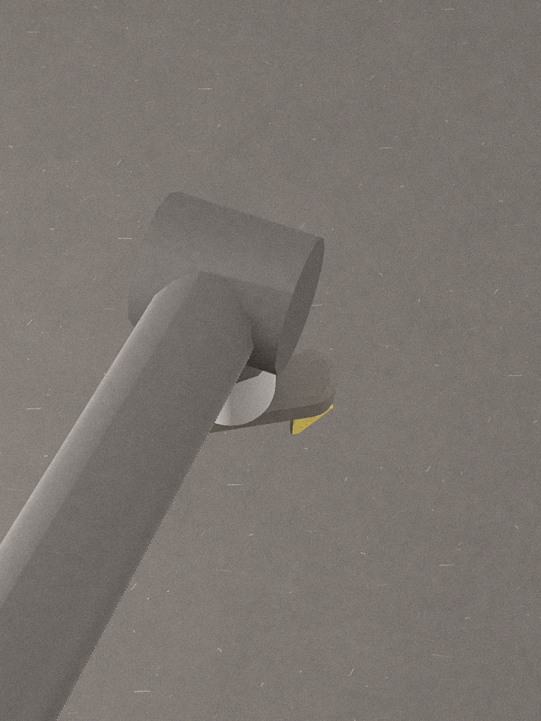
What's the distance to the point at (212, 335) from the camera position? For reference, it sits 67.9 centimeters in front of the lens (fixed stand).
67.9 centimeters
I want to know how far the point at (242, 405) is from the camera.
82.9 centimeters
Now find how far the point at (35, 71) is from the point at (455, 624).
70.8 centimeters
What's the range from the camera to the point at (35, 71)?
142.1 centimeters
